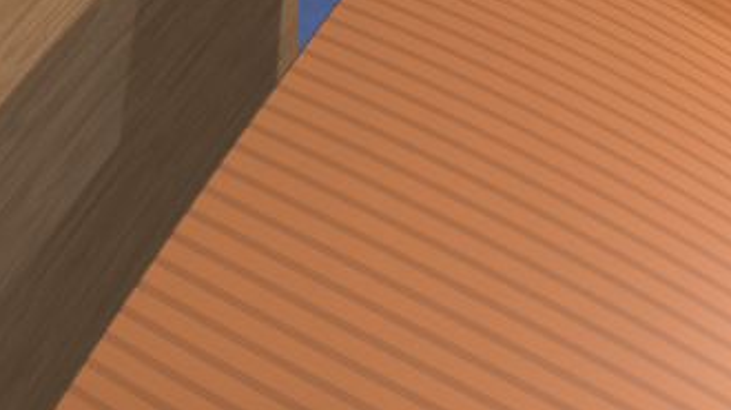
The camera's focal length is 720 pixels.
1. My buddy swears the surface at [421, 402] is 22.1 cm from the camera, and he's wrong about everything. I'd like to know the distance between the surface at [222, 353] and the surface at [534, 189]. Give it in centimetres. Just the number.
14.7
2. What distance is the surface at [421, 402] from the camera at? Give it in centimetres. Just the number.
25.5
